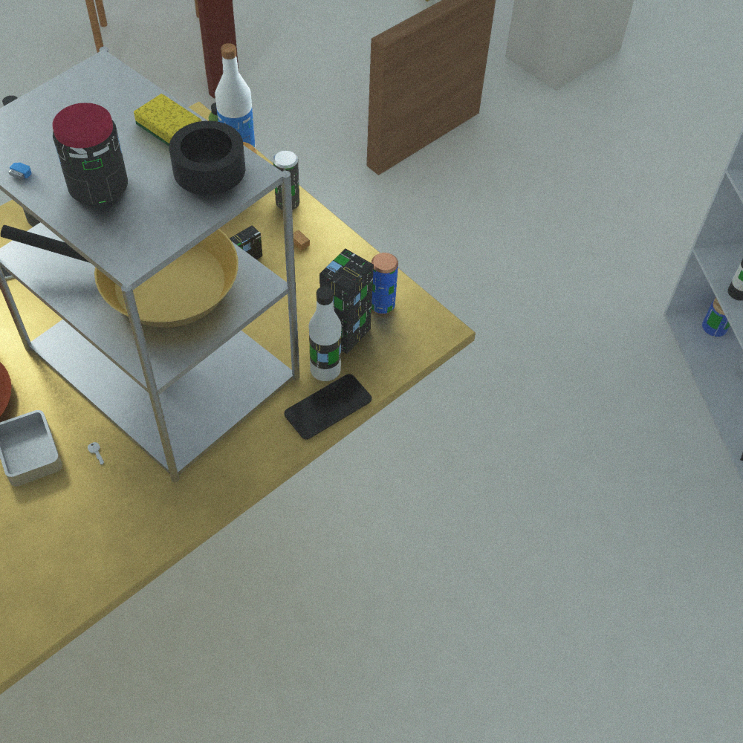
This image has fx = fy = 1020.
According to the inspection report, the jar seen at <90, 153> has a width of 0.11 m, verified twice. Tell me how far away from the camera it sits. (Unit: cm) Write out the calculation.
Actual span ≈ 11.0 cm, as given
Edges: (59, 161), (120, 146)
Apparent span = √((120 − 59)² + (161 − 146)²) = 63 px
Distance from the camera = focal length × actual span ÷ apparent span = 1020 × 11.0 ÷ 63 = 178.1 cm
